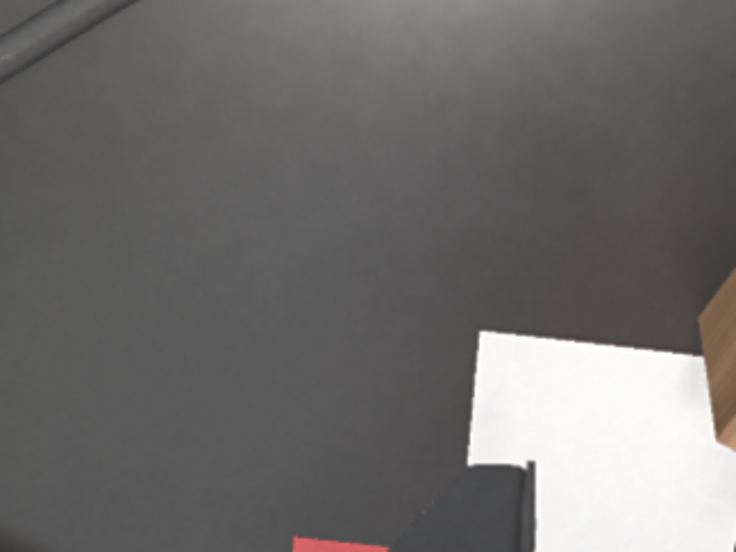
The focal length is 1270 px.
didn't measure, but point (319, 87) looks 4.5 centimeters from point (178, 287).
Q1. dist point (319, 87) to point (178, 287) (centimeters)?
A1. 4 centimeters

